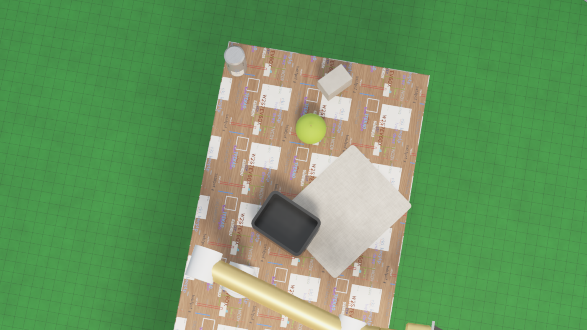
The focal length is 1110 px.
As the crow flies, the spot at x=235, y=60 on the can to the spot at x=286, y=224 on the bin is 0.45 m.
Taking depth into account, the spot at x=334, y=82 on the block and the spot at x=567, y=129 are 1.12 m apart.
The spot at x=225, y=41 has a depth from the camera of 3.74 m.
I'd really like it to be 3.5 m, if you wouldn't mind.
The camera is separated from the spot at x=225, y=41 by 3.74 m.
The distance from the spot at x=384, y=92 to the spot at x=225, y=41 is 0.93 m.
